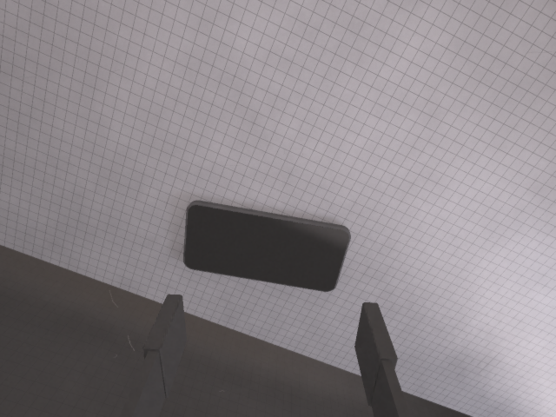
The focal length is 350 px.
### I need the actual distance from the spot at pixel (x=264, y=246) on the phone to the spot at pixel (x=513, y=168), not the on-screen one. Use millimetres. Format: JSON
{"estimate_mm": 226}

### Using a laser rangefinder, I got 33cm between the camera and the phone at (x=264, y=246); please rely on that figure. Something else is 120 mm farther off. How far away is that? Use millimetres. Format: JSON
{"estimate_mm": 450}

